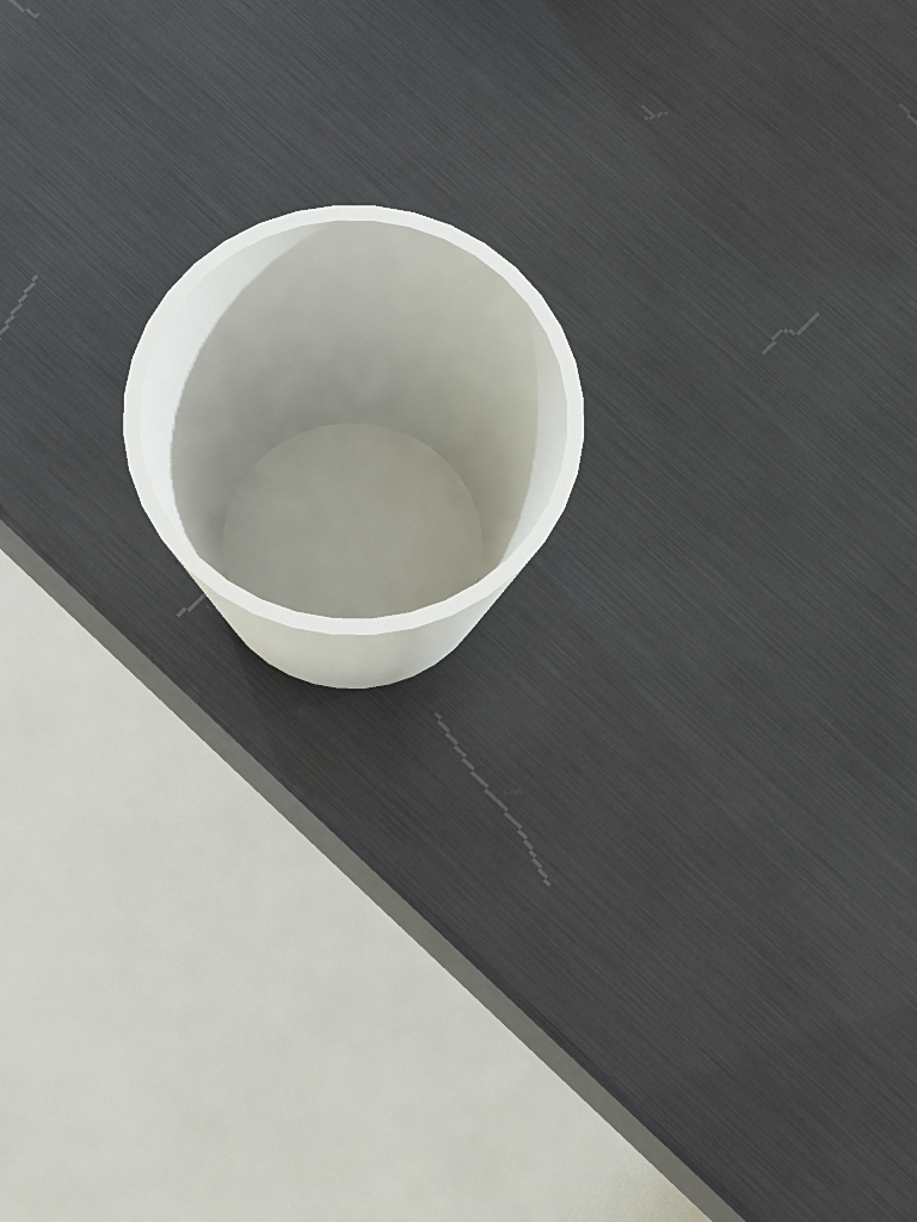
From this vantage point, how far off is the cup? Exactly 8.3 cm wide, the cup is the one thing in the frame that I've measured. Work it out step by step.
Real size = 8.3 cm (from the question)
Opposite edges: (174, 284), (518, 570)
Size in pixels = √((518 − 174)² + (570 − 284)²) = 447 px
Focal length ≈ 3280 px
Depth = focal length × real size ÷ size in pixels = 3280 × 8.3 ÷ 447 = 60.9 cm
